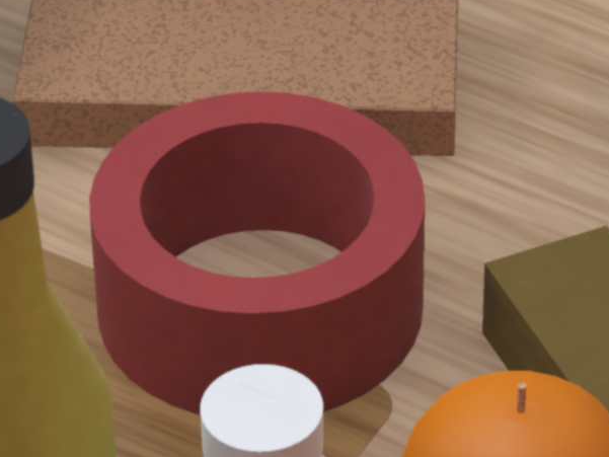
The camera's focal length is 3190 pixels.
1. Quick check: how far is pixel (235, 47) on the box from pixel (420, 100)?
7.2 cm.
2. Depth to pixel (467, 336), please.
105.3 cm.
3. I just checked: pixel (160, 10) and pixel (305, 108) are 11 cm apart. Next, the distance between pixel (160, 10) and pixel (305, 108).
11 cm.
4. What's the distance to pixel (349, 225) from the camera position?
111 cm.
